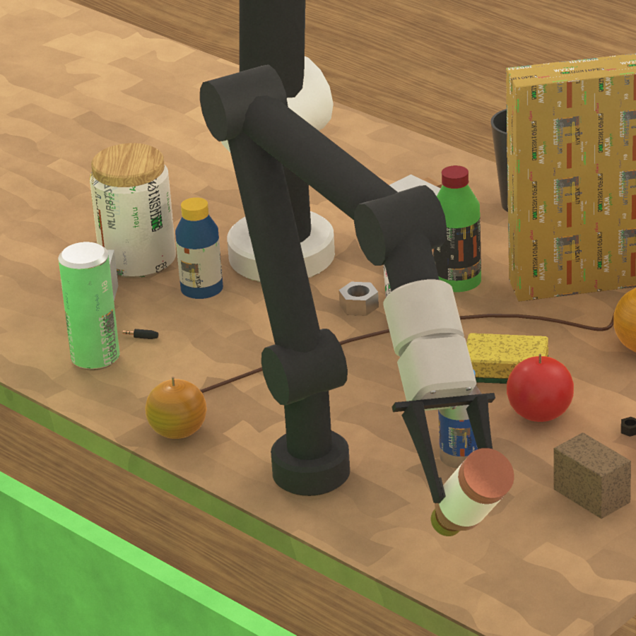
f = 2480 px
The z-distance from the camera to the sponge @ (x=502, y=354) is 2.63 metres.
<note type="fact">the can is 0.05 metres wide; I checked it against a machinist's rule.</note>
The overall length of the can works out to 0.13 metres.
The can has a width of 0.05 metres.
